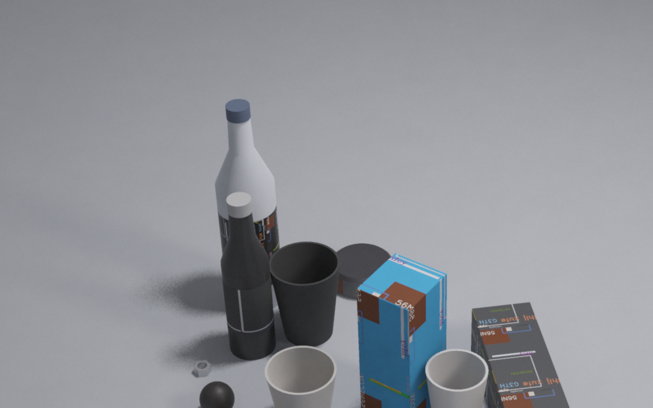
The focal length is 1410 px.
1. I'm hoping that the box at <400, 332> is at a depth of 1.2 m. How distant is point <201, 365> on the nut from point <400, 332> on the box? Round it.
Approx. 0.3 m
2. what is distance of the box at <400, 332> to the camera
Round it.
Approx. 1.6 m
